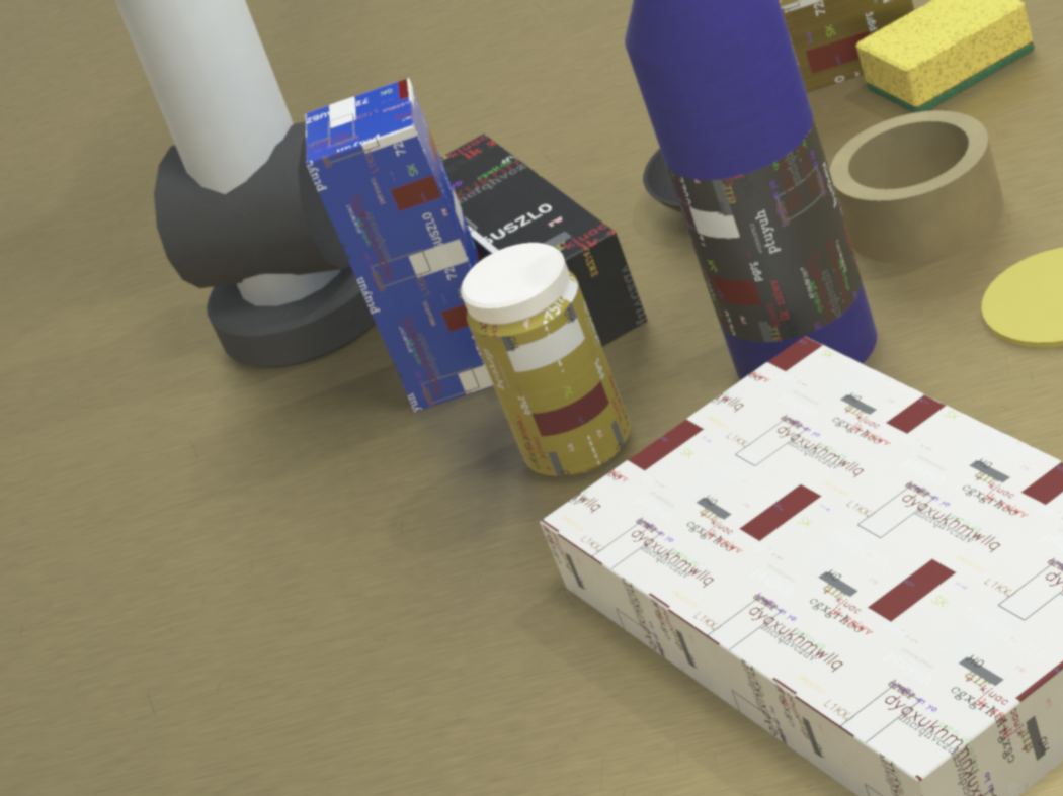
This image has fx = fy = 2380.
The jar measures 0.07 meters across.
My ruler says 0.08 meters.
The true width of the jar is 0.08 meters.
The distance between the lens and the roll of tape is 1.76 meters.
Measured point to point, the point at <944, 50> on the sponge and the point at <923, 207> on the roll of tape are 0.24 meters apart.
